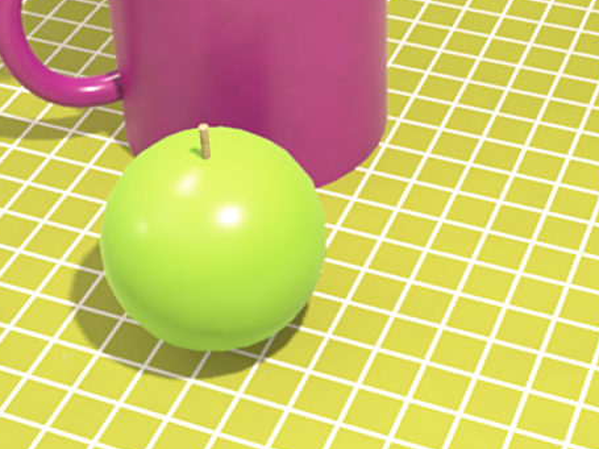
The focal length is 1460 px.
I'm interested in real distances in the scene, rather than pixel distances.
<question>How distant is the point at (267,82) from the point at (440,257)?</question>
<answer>2.9 inches</answer>
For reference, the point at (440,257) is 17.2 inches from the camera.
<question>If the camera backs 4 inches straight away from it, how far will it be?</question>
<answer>21.2 inches</answer>
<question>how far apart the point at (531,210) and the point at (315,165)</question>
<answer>2.7 inches</answer>
